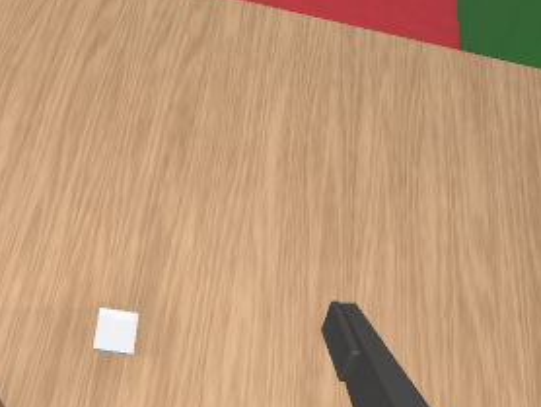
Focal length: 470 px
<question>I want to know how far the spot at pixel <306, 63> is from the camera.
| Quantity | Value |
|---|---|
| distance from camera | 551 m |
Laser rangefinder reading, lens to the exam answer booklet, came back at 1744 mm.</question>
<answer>I think there's been a mix-up: it looks like 551 mm, not 551 m.</answer>
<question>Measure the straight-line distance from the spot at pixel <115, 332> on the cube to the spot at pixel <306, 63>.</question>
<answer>361 mm</answer>
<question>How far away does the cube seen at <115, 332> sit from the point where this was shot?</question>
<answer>345 mm</answer>
